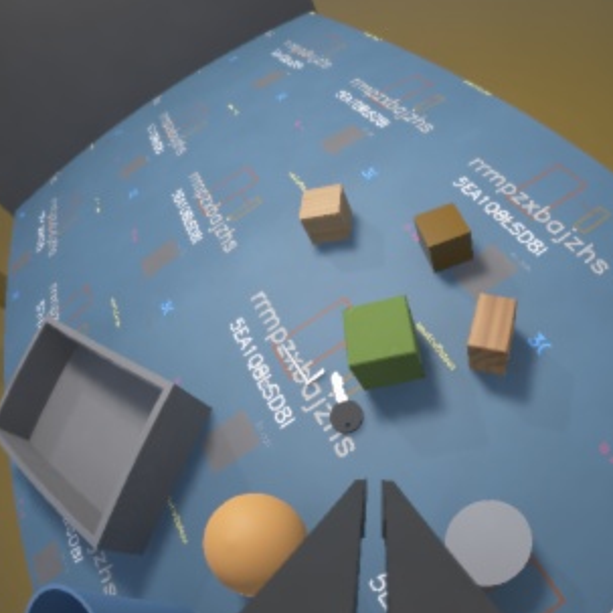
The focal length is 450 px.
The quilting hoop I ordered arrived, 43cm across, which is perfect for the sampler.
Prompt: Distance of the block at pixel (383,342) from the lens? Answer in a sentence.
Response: The camera sees the block at pixel (383,342) at a depth of 28.2cm.

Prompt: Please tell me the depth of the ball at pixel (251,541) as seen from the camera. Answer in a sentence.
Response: Along the camera's viewing axis, the ball at pixel (251,541) is 22.4cm out.

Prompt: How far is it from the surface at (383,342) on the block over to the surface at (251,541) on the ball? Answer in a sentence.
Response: The straight-line distance between the surface at (383,342) on the block and the surface at (251,541) on the ball is 14.5cm.

